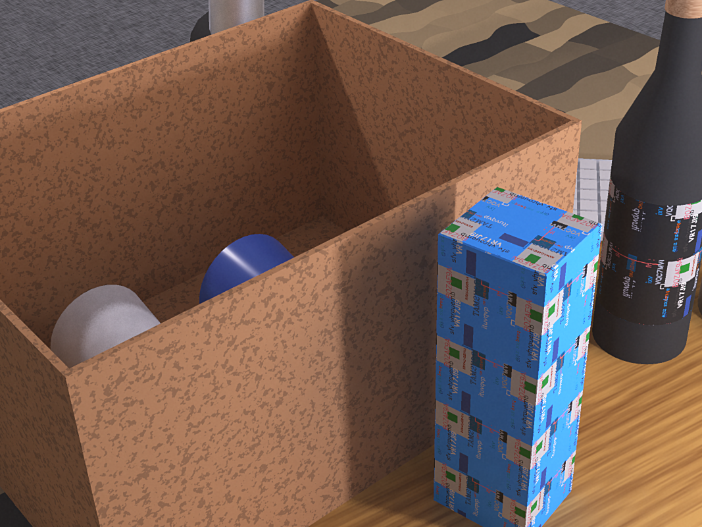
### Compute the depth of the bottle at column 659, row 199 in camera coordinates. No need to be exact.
around 0.82 metres

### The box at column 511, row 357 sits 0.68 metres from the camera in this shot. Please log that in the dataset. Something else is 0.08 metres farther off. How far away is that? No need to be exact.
0.76 metres

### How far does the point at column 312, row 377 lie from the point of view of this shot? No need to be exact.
around 0.72 metres

